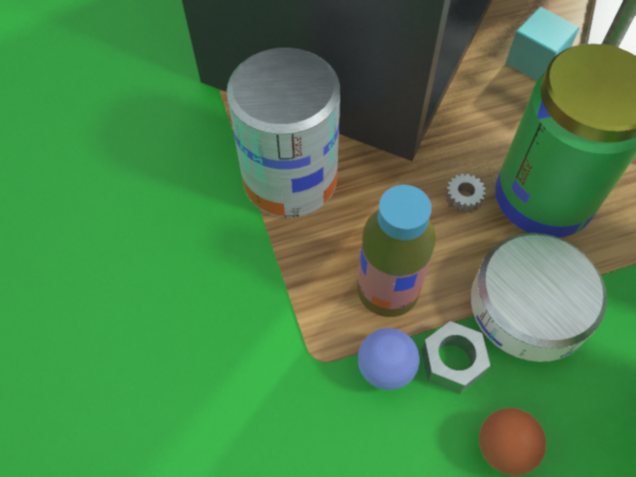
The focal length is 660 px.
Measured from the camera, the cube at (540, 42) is 0.544 m away.
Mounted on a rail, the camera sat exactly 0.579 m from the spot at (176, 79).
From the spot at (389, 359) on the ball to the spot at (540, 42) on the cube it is 0.305 m.
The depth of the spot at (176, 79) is 0.579 m.
